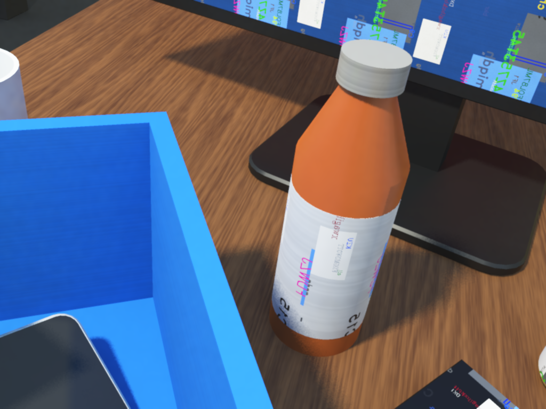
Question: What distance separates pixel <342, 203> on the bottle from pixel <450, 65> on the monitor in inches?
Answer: 8.2

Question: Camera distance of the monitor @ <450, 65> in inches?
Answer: 16.1

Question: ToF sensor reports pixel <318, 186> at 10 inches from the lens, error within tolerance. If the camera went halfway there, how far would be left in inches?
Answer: 5

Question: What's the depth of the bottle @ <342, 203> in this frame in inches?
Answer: 10

